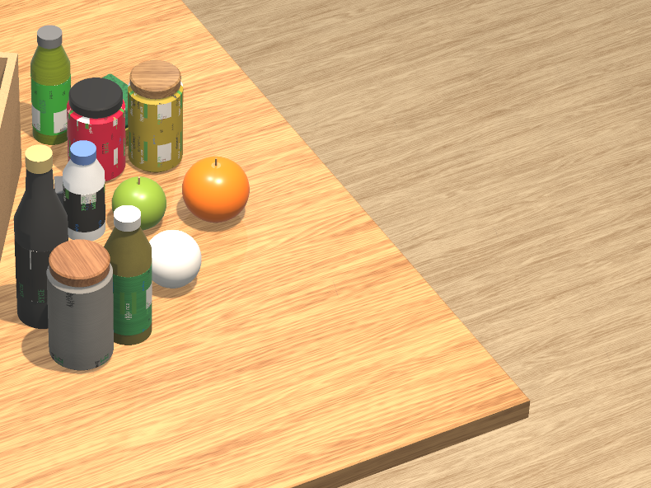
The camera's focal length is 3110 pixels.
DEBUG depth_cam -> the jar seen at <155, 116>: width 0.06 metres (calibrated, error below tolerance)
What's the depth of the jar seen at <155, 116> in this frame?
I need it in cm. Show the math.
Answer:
Real span ≈ 6.0 cm (your figure)
Edge pixels: (128, 116), (182, 116)
Span in pixels = 182 − 128 = 54 px
Distance from the camera = focal length × real span ÷ span in pixels = 3110 × 6.0 ÷ 54 = 345.6 cm
